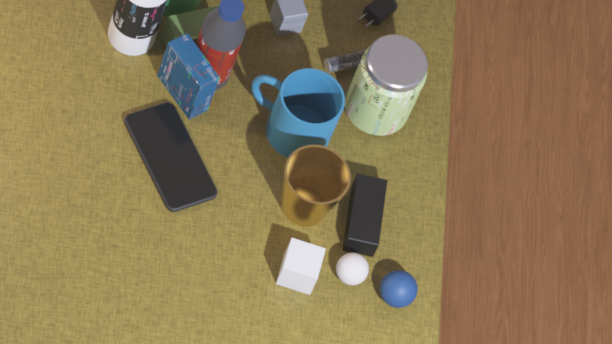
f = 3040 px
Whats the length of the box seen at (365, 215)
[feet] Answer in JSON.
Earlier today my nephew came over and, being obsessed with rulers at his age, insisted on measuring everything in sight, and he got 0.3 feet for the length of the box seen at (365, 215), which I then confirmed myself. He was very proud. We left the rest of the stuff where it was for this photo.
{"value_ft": 0.3}
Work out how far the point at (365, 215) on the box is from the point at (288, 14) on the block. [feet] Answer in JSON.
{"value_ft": 0.9}
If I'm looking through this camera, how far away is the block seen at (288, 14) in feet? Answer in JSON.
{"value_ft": 11.5}
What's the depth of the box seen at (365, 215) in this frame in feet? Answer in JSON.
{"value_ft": 11.2}
